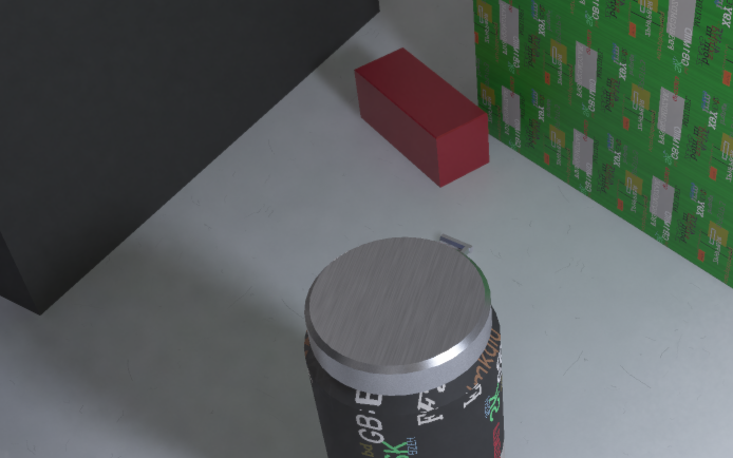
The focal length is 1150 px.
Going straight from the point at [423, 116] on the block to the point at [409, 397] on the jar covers 25.5 centimeters.
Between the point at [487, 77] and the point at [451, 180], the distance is 5.8 centimeters.
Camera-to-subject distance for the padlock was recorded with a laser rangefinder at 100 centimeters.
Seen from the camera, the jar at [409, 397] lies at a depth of 38.2 centimeters.
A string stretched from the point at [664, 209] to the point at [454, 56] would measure 20 centimeters.
